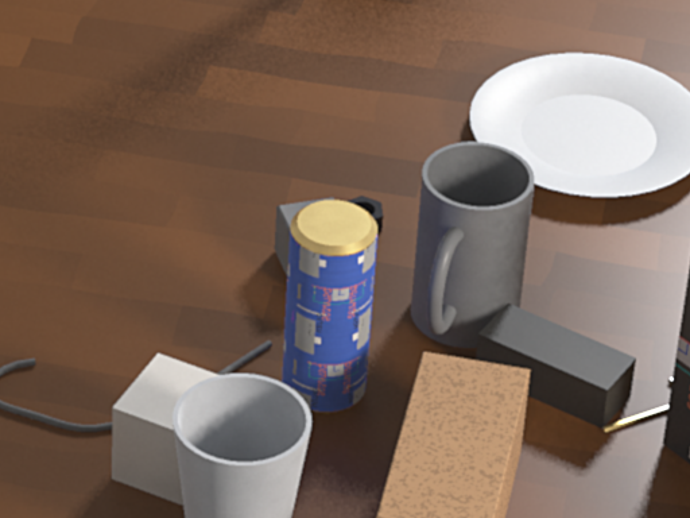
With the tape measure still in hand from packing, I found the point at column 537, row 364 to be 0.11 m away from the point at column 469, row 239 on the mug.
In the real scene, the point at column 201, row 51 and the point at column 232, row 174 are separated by 0.18 m, point to point.
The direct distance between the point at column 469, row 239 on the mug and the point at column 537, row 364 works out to 0.11 m.
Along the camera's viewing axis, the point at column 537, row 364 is 2.57 m out.
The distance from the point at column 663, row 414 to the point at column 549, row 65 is 0.45 m.
